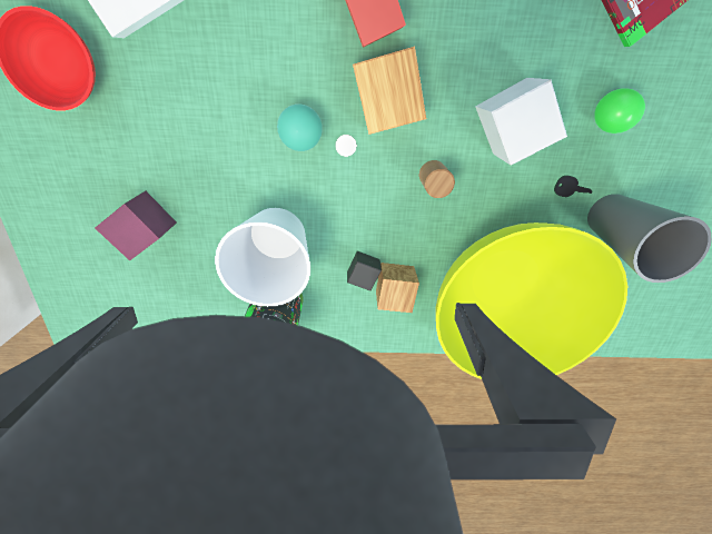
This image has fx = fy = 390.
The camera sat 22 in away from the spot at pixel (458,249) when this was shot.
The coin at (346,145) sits 19 in from the camera.
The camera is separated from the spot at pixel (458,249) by 22 in.
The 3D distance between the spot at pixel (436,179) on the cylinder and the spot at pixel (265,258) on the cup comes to 10 in.
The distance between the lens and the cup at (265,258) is 22 in.
